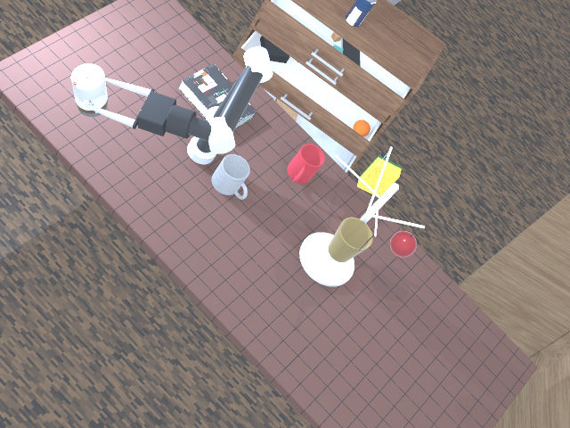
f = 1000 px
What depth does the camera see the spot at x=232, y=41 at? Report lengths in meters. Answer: 4.19
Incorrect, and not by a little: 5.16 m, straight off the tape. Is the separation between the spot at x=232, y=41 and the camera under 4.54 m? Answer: no
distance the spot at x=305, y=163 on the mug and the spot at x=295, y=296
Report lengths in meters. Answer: 0.45
